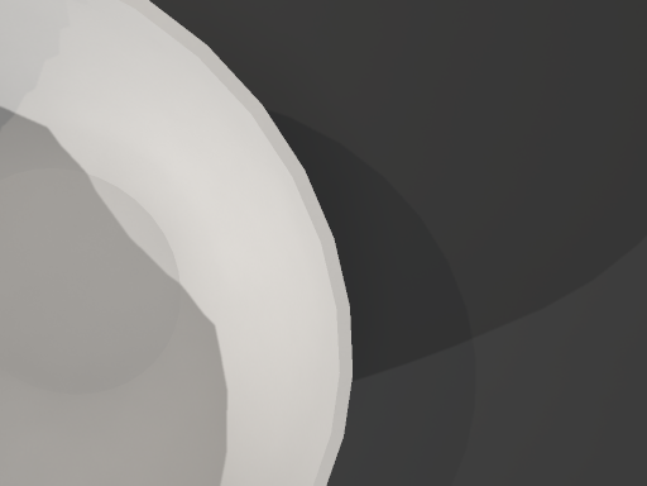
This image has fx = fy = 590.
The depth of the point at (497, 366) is 8 inches.
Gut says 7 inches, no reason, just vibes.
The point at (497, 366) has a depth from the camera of 8 inches.
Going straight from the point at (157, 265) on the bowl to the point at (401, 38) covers 4 inches.
